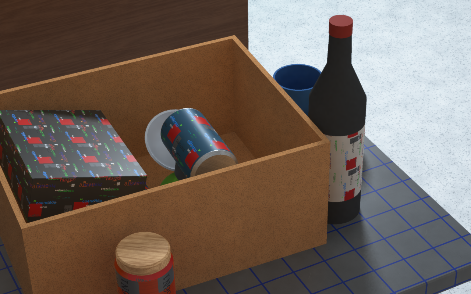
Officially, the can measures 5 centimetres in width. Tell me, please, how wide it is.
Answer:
5 centimetres
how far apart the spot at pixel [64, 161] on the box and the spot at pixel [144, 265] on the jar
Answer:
15 centimetres
